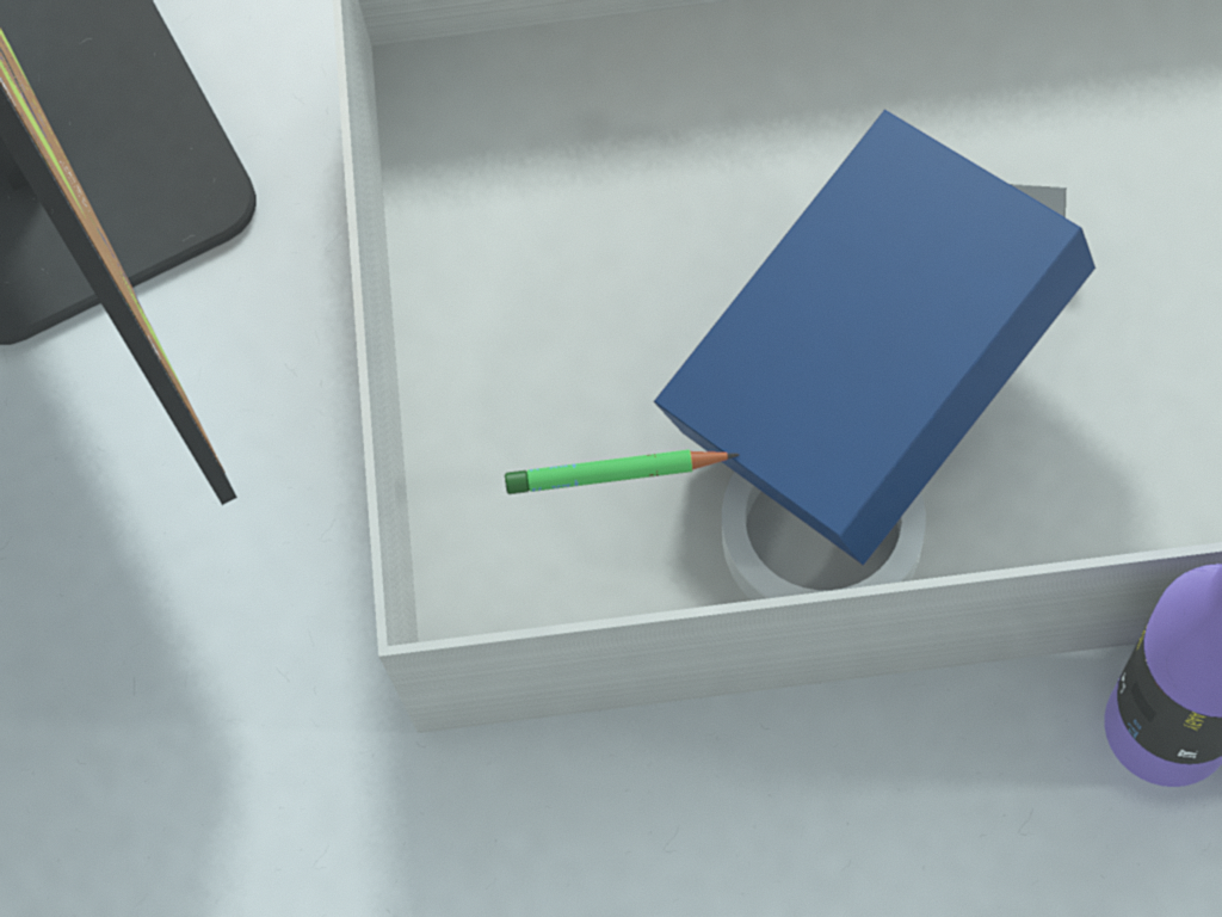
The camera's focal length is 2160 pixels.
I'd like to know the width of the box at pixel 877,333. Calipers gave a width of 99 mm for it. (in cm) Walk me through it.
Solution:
True span = 9.9 cm (your figure)
So the width is 9.9 cm.
